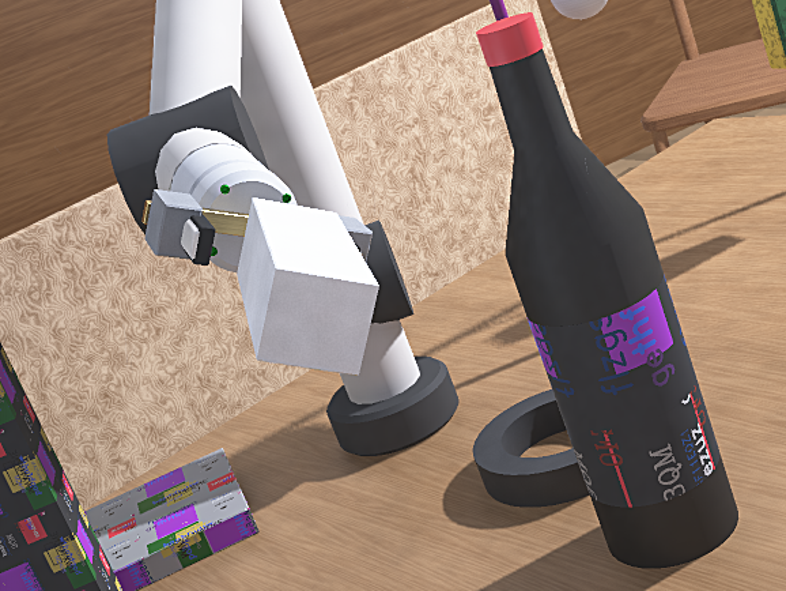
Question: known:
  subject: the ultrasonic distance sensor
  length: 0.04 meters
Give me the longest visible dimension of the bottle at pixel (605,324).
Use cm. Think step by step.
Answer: Depth: about 67.5 cm
Endpoints: (503, 20), (684, 562)
Apparent size = sqrt((684 - 503)^2 + (562 - 20)^2) = 571 px
Focal length: about 1310 px
Physical size = depth * apparent size / focal length = 67.5 * 571 / 1310 = 29.4 cm
